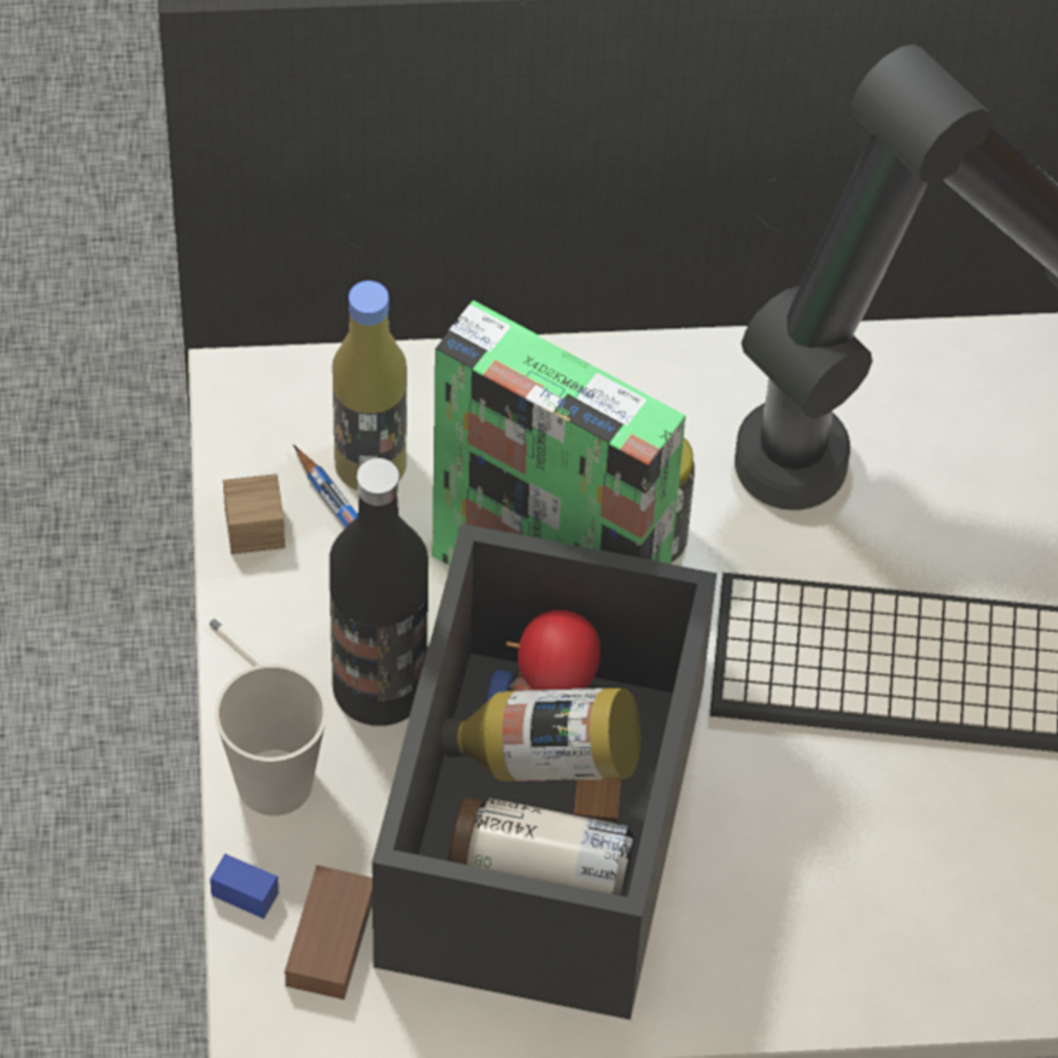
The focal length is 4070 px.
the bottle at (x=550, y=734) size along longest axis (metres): 0.15
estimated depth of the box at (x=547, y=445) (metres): 3.07
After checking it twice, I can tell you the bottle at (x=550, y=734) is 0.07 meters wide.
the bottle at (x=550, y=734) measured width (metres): 0.07
